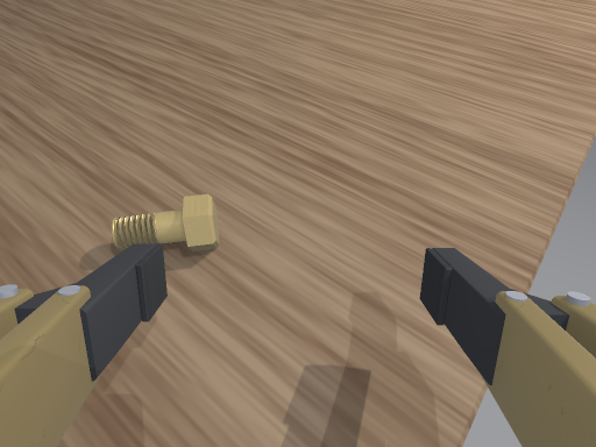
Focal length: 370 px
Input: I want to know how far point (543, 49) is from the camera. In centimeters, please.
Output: 36.3
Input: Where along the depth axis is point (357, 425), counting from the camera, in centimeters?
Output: 13.4
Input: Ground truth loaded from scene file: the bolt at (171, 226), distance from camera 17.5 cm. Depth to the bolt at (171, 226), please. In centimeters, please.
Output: 17.5
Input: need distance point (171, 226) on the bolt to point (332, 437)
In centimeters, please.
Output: 11.3
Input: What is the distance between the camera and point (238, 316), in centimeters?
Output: 16.3
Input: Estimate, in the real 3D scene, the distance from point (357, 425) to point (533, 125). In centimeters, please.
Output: 25
